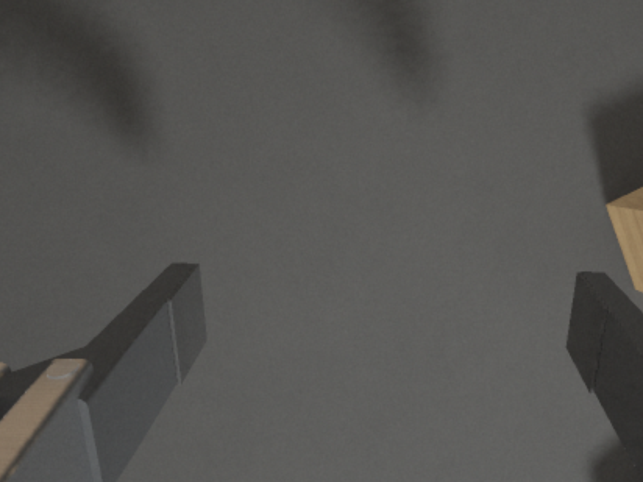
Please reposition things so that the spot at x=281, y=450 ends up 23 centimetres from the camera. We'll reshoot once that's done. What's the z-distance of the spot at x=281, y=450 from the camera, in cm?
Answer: Close to 21 centimetres.
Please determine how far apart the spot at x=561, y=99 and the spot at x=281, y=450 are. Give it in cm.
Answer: They're about 17 centimetres apart.
